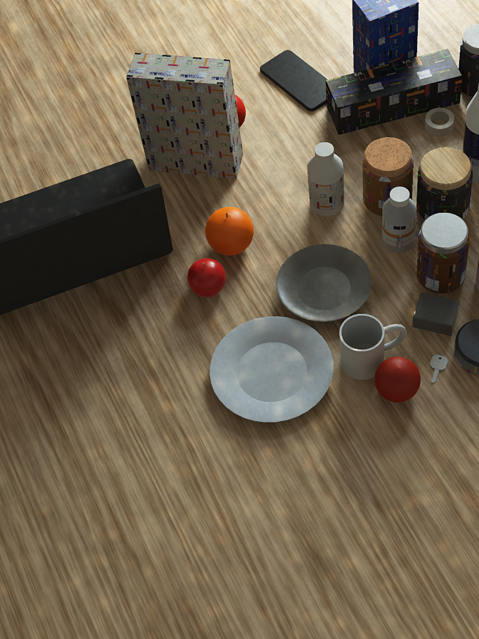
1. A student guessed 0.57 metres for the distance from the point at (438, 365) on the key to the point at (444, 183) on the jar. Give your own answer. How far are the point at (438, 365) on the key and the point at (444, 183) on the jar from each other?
About 0.29 metres.
